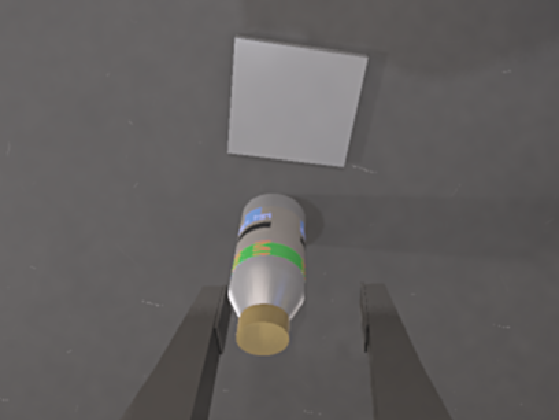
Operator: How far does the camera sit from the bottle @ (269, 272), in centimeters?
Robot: It's about 29.5 centimeters away.
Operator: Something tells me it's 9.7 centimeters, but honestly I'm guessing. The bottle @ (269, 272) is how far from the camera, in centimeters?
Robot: 29.5 centimeters, roughly.
